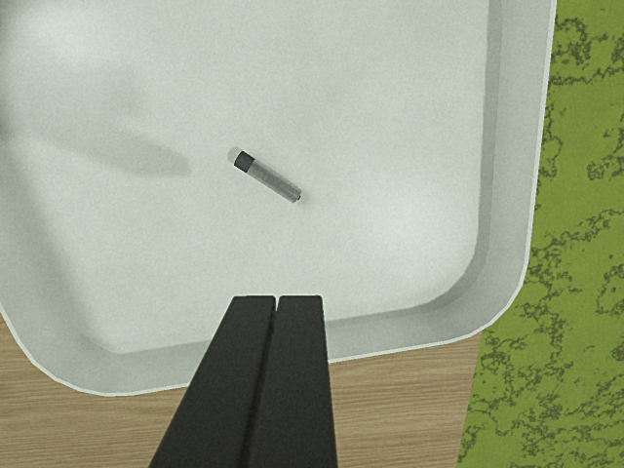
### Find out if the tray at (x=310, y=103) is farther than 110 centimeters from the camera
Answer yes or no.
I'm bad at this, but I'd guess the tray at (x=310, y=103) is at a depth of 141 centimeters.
no

